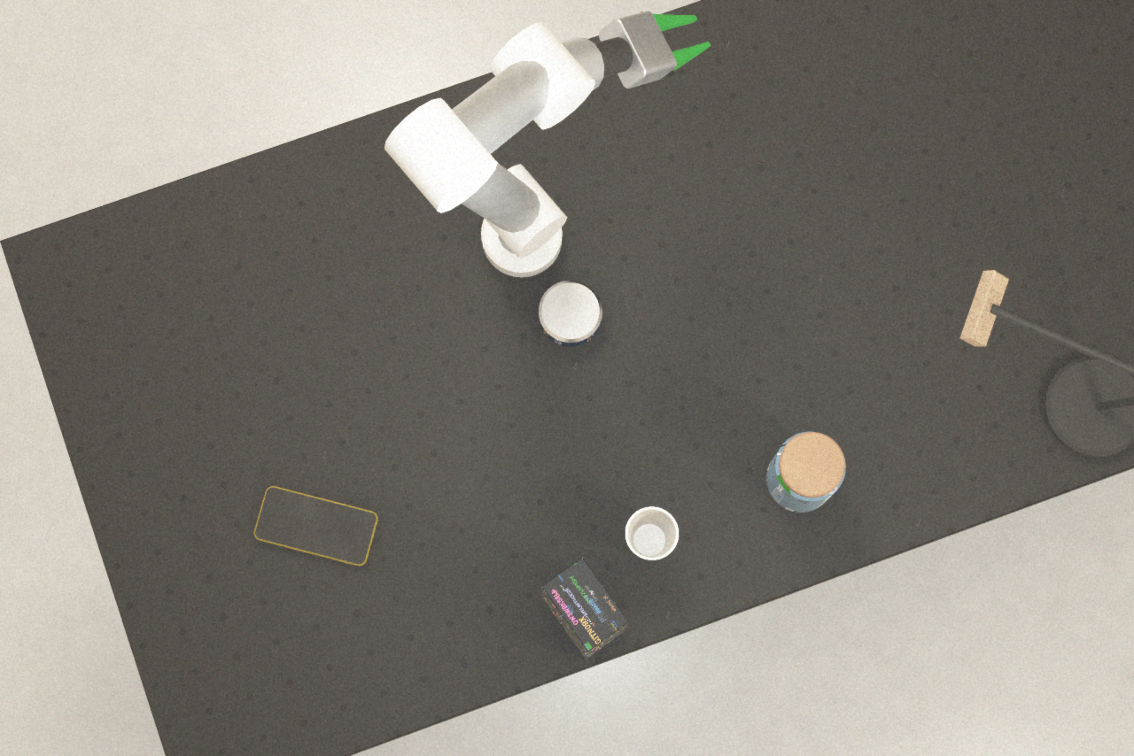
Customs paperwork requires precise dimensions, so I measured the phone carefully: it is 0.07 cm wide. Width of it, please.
That 0.07 cm doesn't fit this picture. I'd estimate 0.07 m.
